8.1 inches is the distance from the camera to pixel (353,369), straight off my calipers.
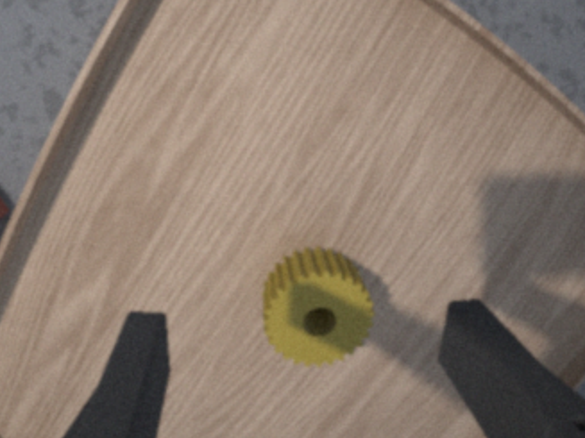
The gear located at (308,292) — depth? About 6.6 inches.
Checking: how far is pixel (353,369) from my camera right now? 8.1 inches.
